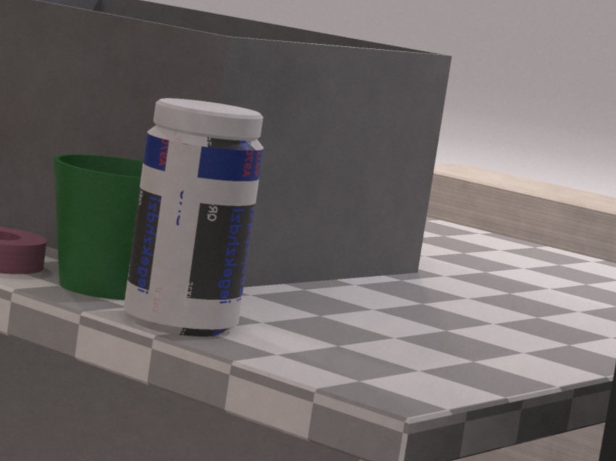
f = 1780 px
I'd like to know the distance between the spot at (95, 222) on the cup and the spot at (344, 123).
24.1 centimeters
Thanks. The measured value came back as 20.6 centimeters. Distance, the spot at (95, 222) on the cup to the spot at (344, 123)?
20.6 centimeters
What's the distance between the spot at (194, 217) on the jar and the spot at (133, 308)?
5.9 centimeters
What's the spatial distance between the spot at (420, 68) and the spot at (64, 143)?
23.4 centimeters
